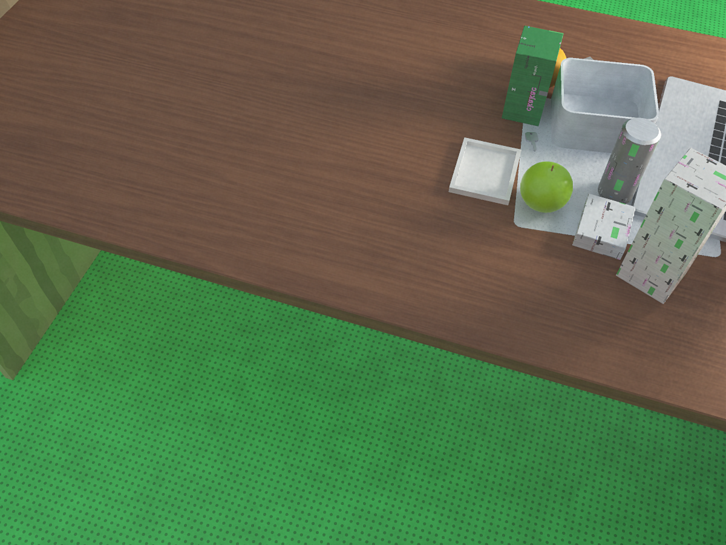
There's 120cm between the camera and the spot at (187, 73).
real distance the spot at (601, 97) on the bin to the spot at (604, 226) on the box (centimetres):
28.7
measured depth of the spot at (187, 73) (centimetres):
120
